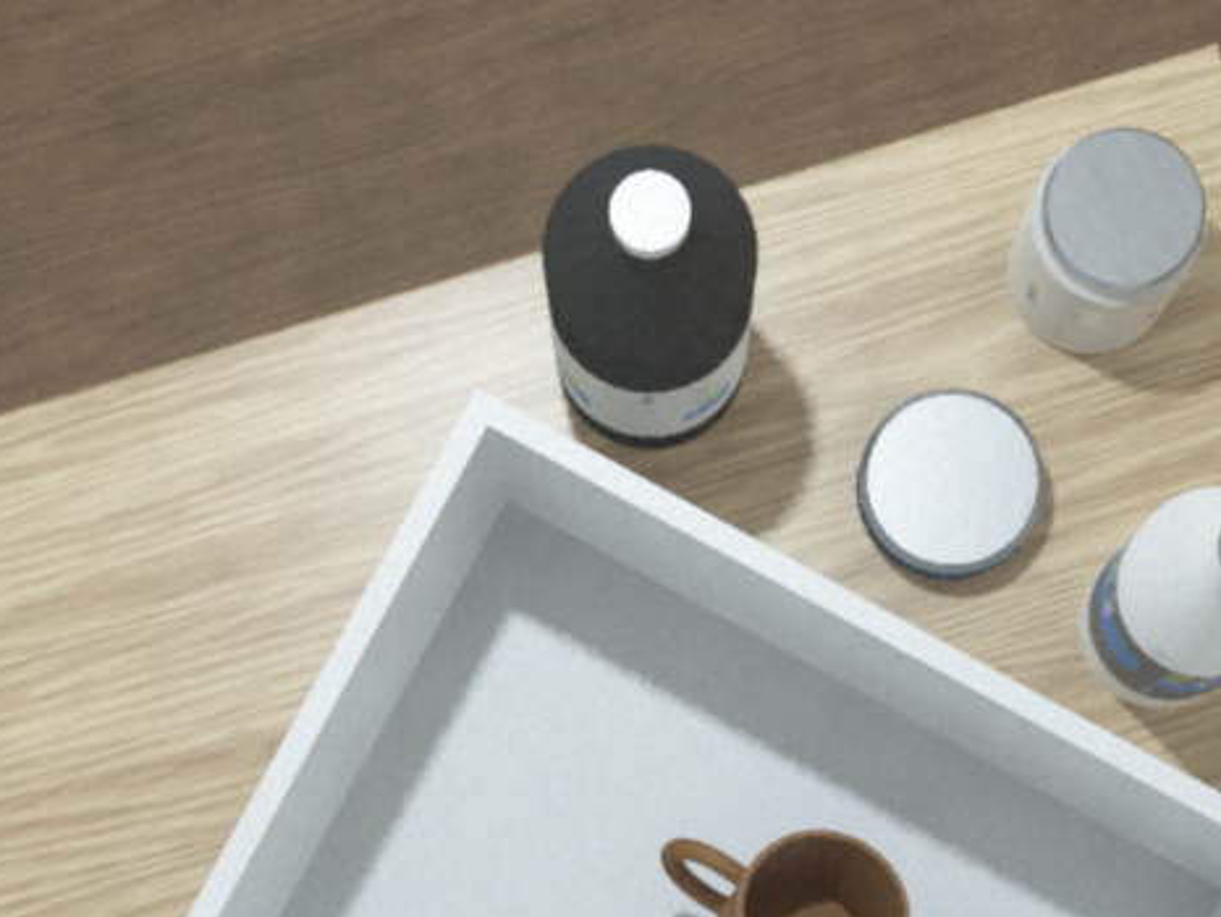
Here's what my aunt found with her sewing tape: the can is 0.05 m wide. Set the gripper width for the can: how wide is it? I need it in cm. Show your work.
True size ≈ 5.0 cm, as given
Answer: 5.0 cm
